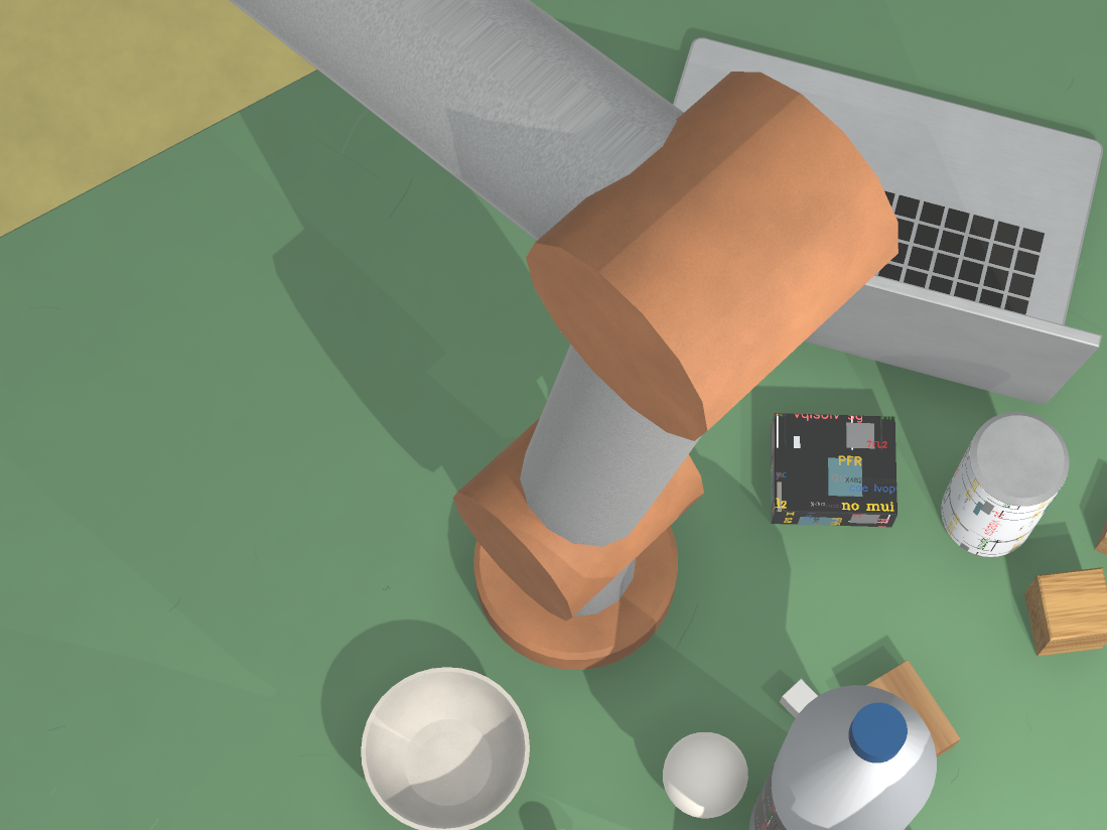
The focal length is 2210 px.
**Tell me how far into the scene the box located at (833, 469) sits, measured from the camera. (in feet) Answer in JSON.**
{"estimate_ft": 5.1}

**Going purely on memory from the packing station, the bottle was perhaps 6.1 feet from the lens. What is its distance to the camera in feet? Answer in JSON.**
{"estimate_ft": 4}

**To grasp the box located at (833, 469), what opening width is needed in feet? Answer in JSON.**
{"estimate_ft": 0.3}

